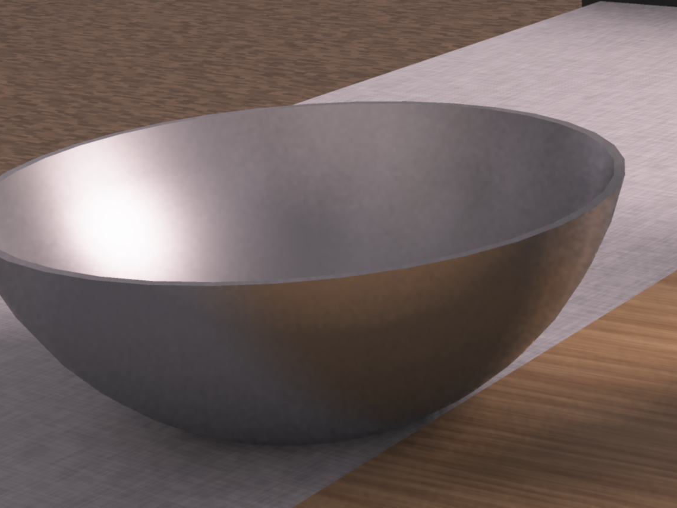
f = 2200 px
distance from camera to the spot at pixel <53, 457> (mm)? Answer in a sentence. The camera sees the spot at pixel <53, 457> at a depth of 605 mm.
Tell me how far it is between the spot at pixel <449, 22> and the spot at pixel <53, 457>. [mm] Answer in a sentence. As the crow flies, the spot at pixel <449, 22> to the spot at pixel <53, 457> is 4106 mm.
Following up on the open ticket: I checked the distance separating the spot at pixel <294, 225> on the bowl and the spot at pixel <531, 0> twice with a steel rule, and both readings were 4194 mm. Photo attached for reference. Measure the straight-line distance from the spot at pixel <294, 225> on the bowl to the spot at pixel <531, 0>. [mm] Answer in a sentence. The straight-line distance between the spot at pixel <294, 225> on the bowl and the spot at pixel <531, 0> is 4194 mm.
